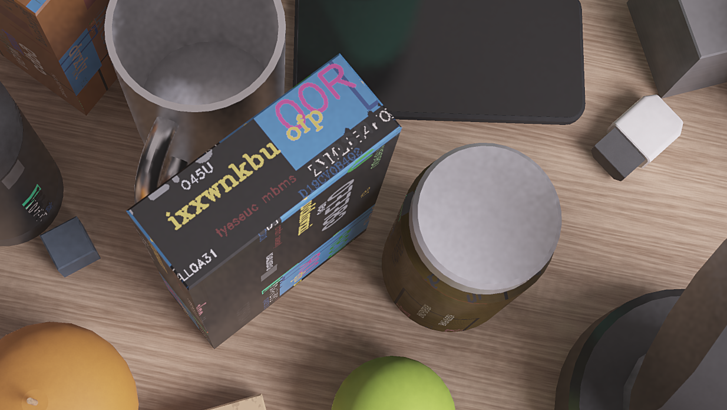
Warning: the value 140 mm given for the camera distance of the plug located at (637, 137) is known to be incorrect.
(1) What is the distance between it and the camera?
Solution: The plug located at (637, 137) sits about 575 mm away.
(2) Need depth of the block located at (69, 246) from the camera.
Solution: 537 mm.
